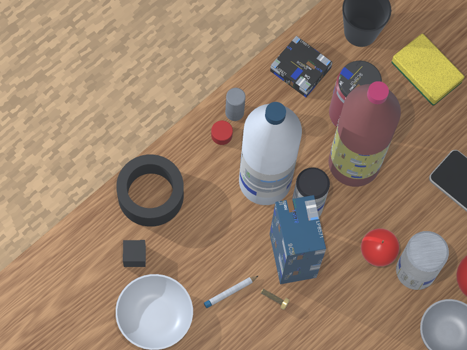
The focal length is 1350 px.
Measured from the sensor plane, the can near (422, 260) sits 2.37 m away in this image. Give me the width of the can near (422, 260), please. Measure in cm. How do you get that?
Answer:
Depth = 237.0 cm (from the question)
Endpoints: (404, 249), (439, 272)
Size in the image = sqrt((439 - 404)^2 + (272 - 249)^2) = 42 px
Actual size = depth * size in the image / focal length = 237.0 * 42 / 1350 = 7.4 cm
